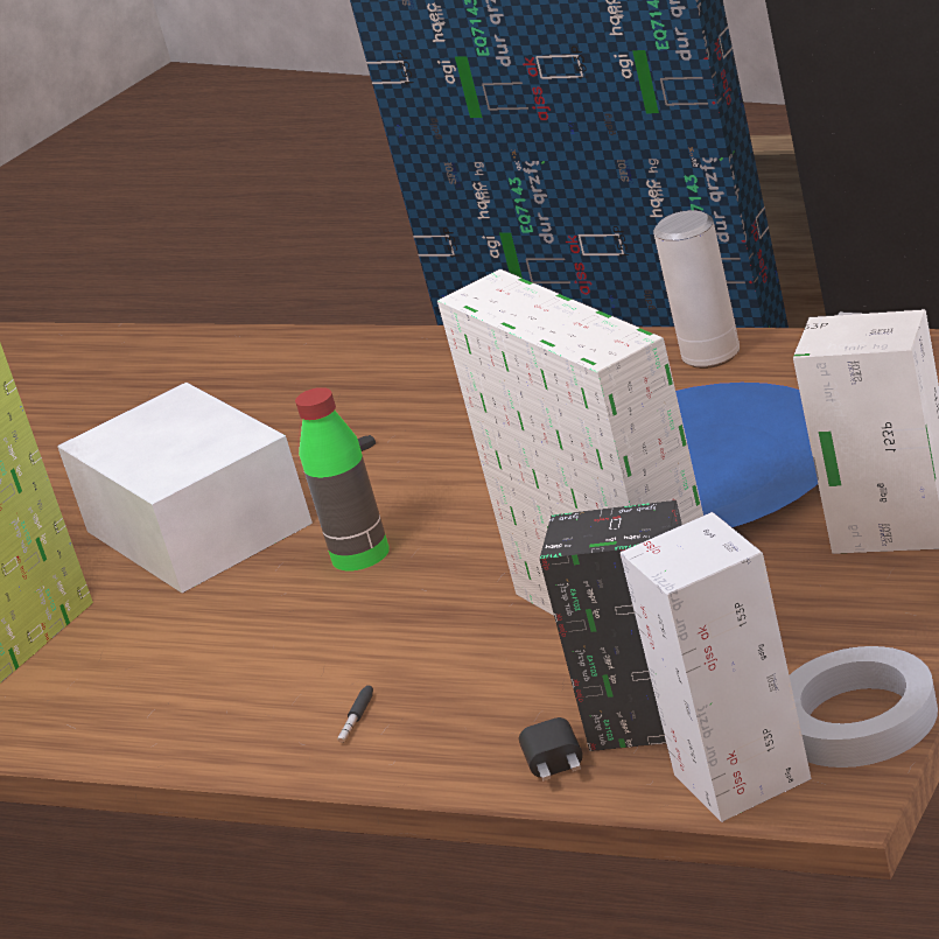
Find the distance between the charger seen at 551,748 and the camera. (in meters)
2.03 m
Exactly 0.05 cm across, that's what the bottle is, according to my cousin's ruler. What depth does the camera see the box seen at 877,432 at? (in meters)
2.16 m
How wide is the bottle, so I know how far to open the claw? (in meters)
0.05 cm can't be right. It looks like about 0.05 m.
